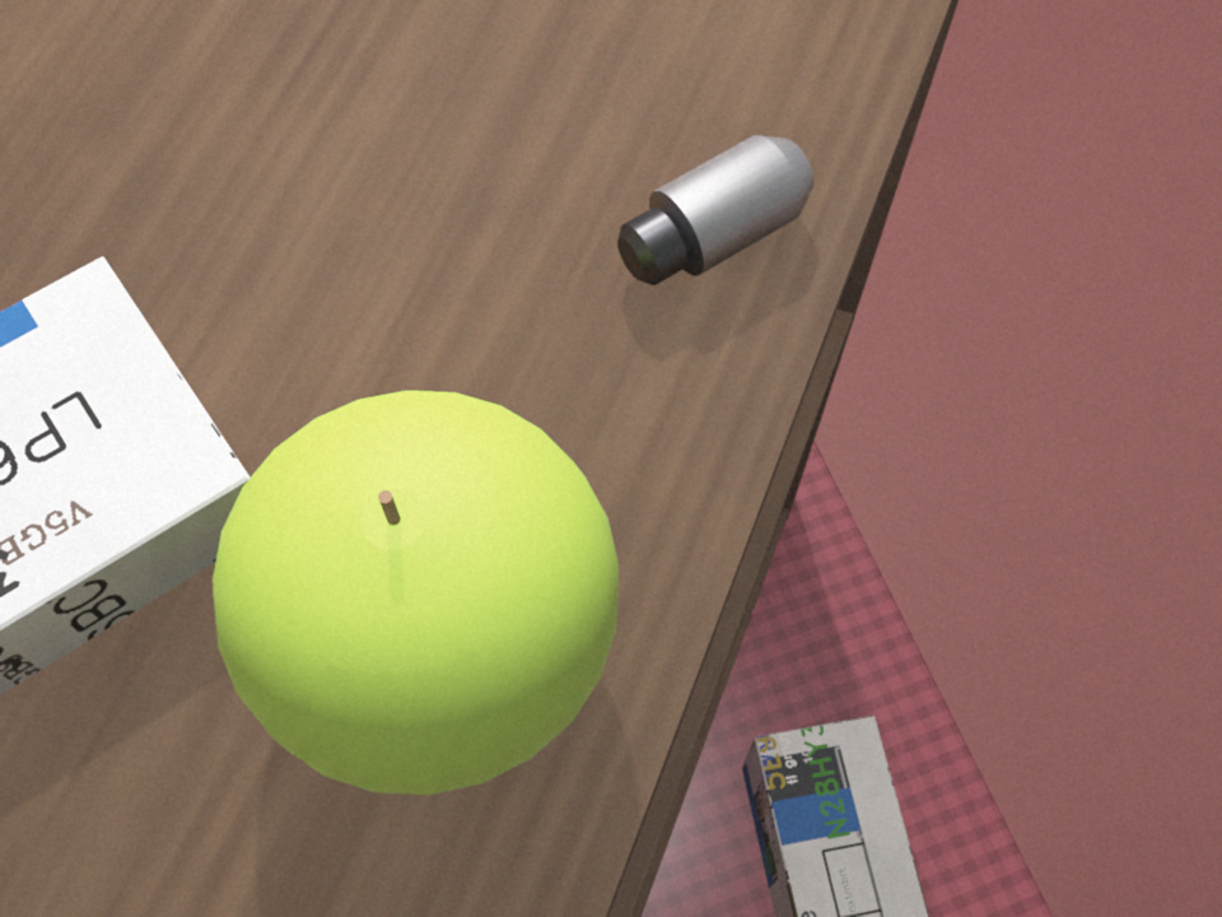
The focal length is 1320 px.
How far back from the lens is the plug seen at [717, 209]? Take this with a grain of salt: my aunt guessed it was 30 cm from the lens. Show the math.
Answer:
Real span ≈ 2.3 cm
Opposite edges: (692, 170), (738, 251)
Span in the image = sqrt((738 - 692)^2 + (251 - 170)^2) = 93 px
Depth = focal length * real span / span in the image = 1320 * 2.3 / 93 = 32.6 cm
